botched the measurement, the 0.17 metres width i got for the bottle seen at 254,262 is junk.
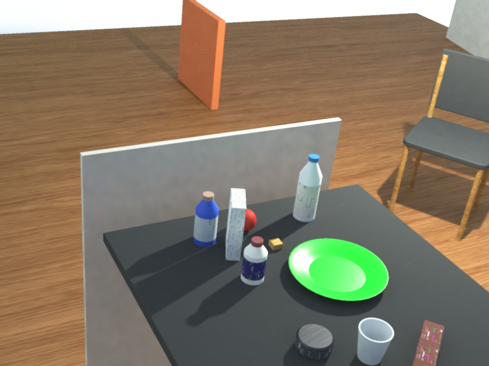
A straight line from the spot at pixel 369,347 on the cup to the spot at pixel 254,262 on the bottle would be 0.36 metres long.
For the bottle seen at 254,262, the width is 0.06 metres.
